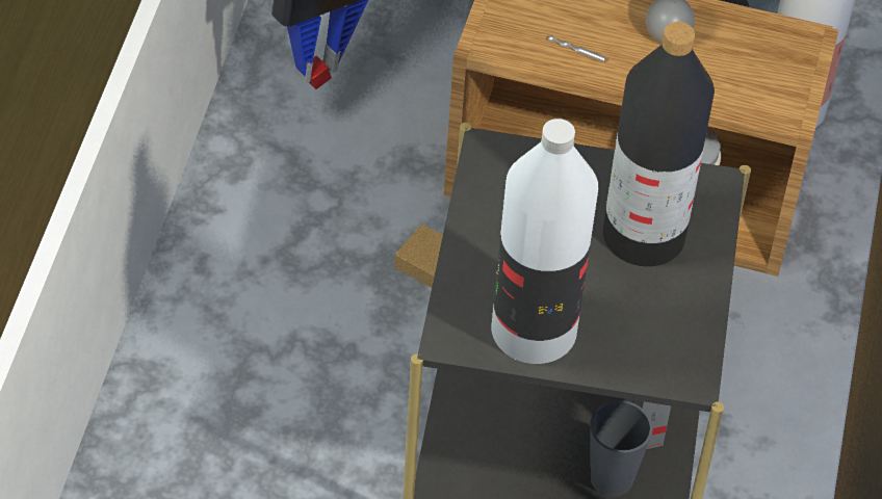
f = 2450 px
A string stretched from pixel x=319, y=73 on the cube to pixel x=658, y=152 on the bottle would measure 0.64 metres.
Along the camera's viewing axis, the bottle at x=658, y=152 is 2.43 metres out.
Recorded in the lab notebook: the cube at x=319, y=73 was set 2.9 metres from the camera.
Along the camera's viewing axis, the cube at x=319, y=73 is 2.9 metres out.
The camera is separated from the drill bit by 2.79 metres.
